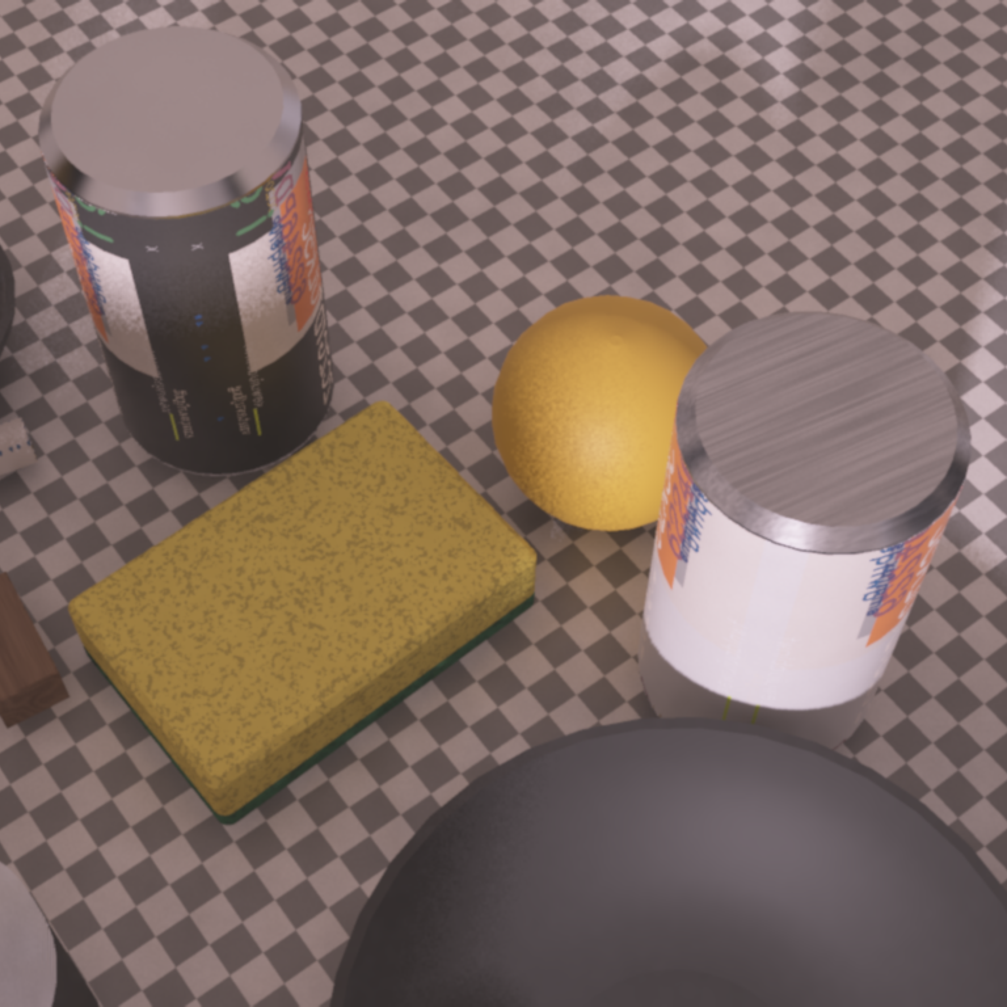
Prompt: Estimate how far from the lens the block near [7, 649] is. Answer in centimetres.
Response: 47.2 cm

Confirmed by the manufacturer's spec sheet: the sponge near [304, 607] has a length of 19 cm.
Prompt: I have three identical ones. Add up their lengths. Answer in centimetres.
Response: 57 cm

